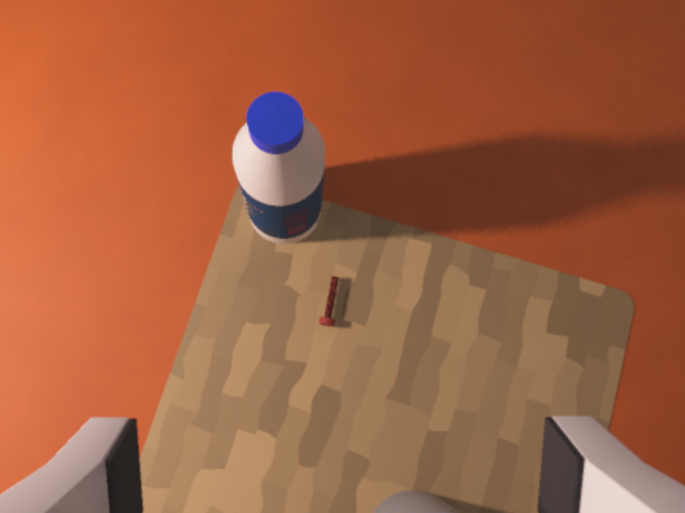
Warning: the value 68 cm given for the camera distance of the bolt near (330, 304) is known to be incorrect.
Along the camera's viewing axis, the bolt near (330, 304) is 47 cm out.
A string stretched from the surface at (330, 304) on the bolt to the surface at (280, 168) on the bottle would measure 13.9 cm.
